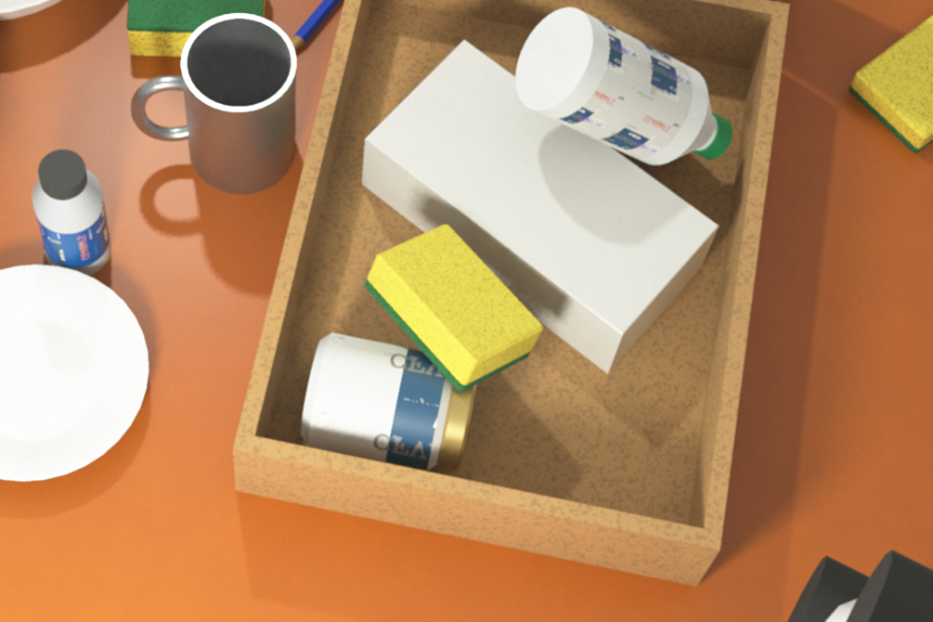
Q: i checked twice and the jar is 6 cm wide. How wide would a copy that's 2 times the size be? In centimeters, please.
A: 12 cm
